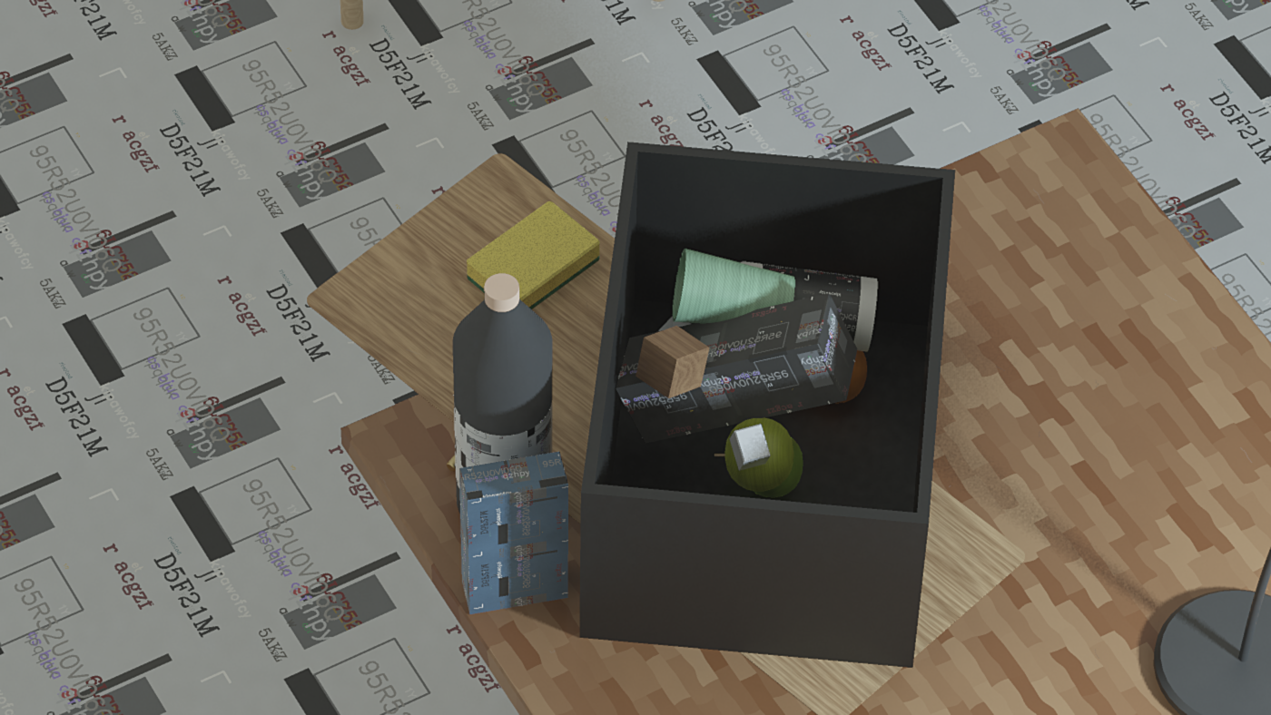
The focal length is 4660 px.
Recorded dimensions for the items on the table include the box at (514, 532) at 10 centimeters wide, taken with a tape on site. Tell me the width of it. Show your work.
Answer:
True span = 10.0 cm, as given
Answer: 10.0 cm
